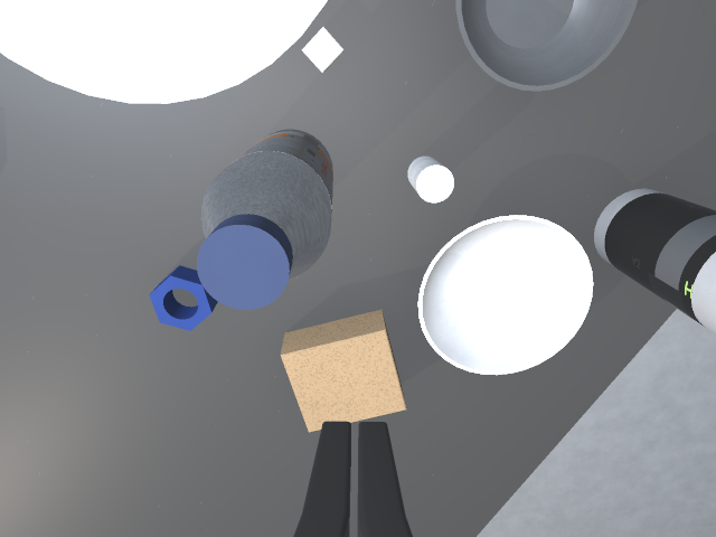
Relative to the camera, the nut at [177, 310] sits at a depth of 0.344 m.
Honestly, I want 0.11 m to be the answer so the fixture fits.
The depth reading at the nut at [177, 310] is 0.344 m.
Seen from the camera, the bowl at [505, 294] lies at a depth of 0.358 m.
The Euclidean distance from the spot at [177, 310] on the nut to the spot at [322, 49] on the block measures 0.207 m.
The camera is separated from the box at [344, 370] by 0.342 m.
